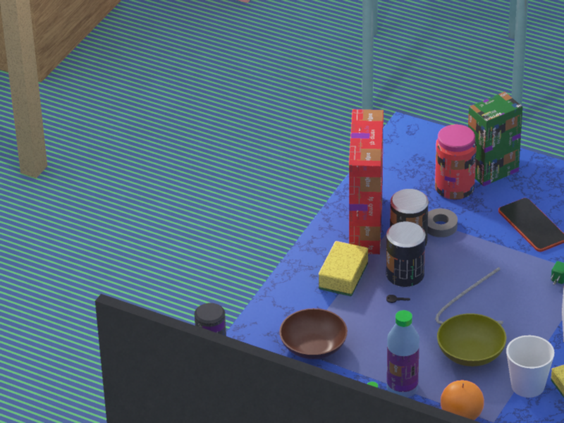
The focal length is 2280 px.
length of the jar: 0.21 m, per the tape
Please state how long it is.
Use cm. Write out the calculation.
Actual size = 21.0 cm, as given
No estimate is needed, so the answer is 21.0 cm.
